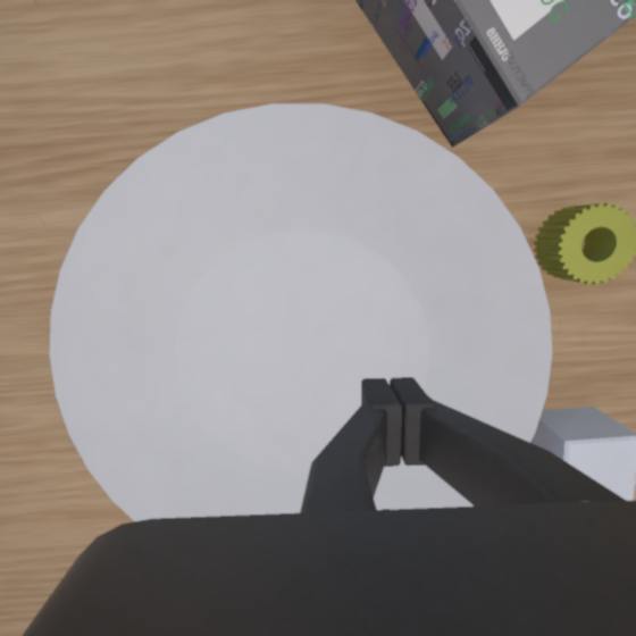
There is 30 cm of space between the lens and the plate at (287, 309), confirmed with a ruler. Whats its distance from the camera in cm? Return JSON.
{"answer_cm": 30}
